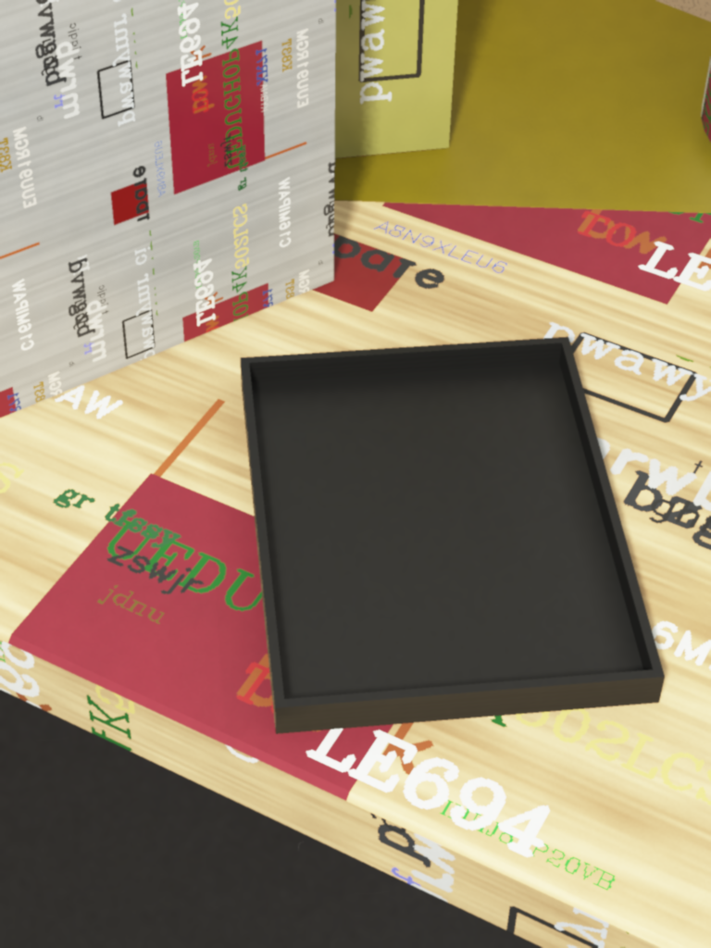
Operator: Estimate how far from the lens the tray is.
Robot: approximately 22 inches
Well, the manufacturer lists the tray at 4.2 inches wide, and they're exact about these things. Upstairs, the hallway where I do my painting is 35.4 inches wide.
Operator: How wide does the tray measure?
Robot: 4.2 inches
